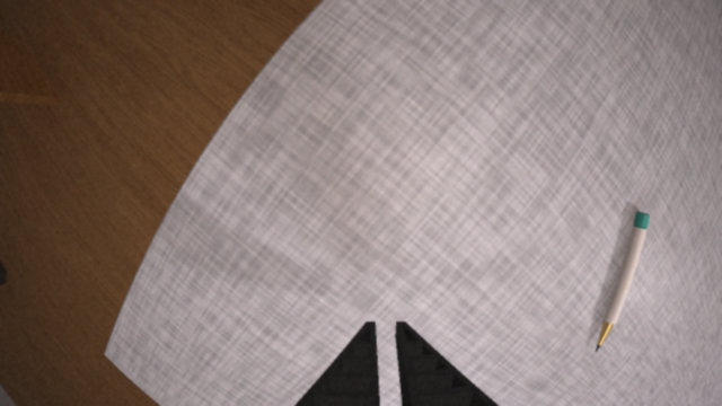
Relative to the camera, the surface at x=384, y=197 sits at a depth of 160 mm.
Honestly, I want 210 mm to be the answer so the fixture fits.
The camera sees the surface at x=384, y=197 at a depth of 160 mm.
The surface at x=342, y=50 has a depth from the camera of 149 mm.
